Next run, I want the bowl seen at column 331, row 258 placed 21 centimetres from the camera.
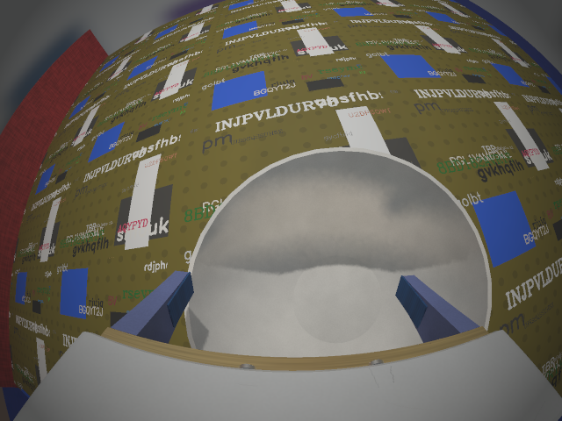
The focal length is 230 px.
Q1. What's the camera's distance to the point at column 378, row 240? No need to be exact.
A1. 17 centimetres.

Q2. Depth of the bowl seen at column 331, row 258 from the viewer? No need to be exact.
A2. 18 centimetres.

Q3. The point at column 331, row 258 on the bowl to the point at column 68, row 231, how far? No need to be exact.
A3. 38 centimetres.

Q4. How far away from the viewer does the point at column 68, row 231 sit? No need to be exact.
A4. 25 centimetres.

